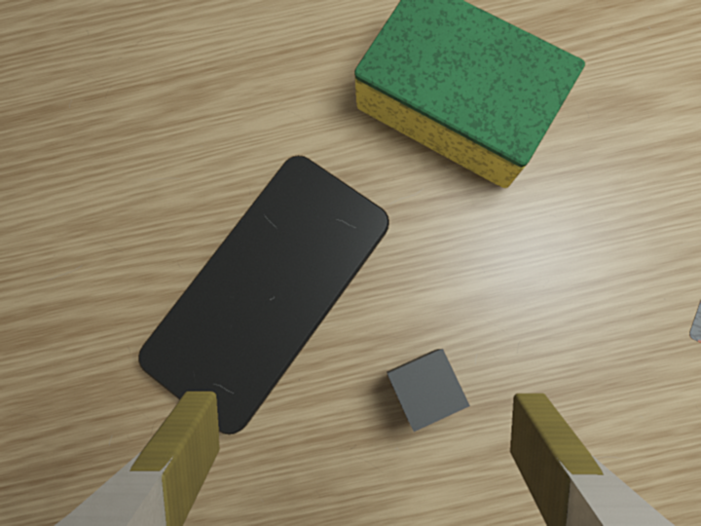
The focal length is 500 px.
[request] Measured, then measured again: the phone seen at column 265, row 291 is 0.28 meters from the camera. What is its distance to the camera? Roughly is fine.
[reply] 0.28 meters
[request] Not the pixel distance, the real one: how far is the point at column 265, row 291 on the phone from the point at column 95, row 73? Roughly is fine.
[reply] Approx. 0.18 meters
